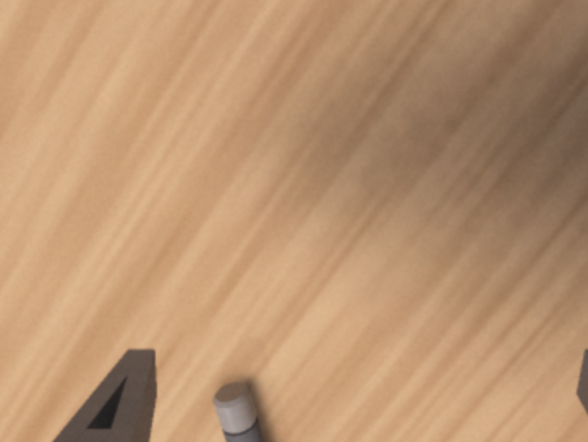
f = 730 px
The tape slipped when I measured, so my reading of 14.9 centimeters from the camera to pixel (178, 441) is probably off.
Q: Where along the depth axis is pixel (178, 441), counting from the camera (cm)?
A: 19.9
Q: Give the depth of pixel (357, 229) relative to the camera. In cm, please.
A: 17.9
